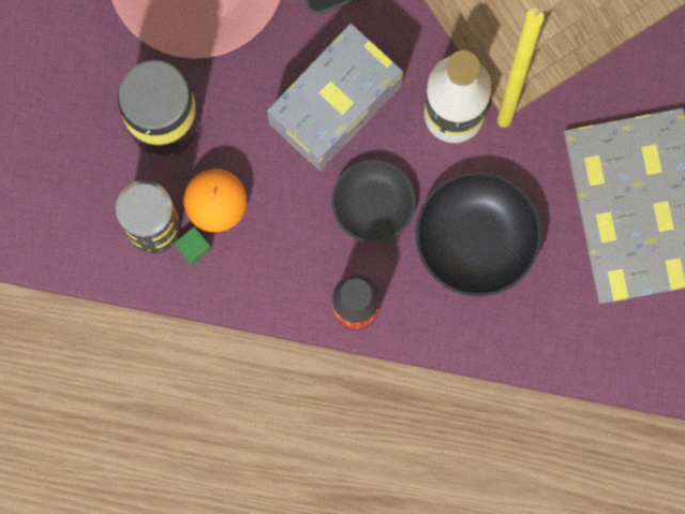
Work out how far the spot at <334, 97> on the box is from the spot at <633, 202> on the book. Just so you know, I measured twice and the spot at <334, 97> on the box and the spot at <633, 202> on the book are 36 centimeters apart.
Straight line: 36 centimeters.
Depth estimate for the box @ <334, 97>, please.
It's 305 centimeters away.
